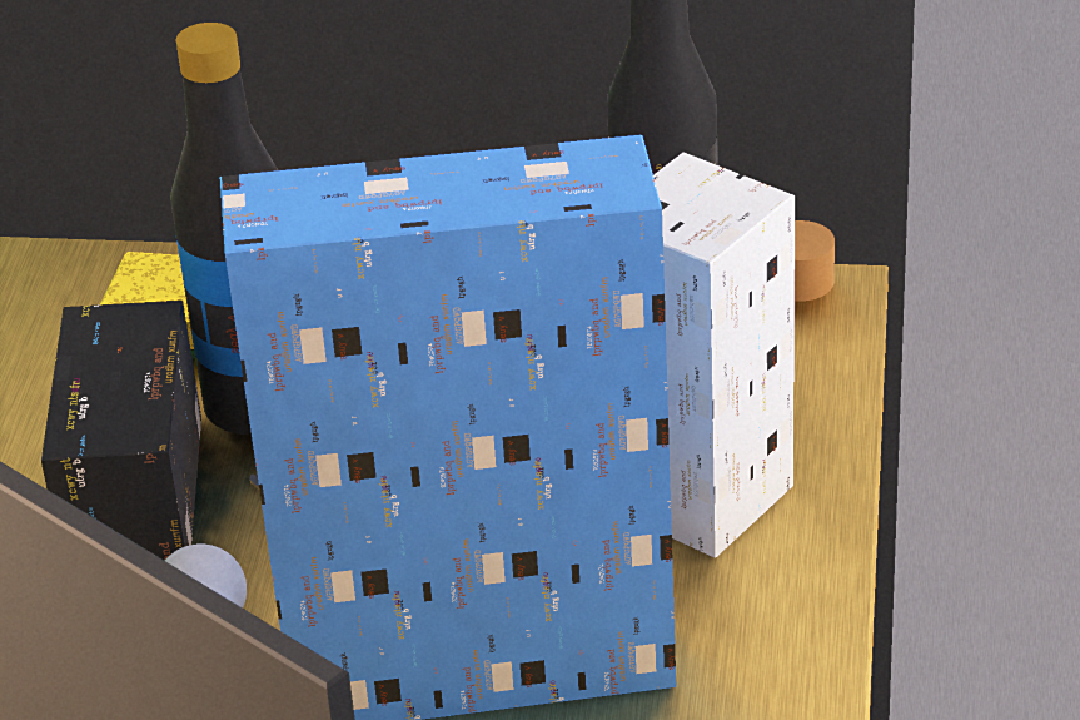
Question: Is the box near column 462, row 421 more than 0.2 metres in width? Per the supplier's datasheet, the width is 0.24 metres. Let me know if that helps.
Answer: yep

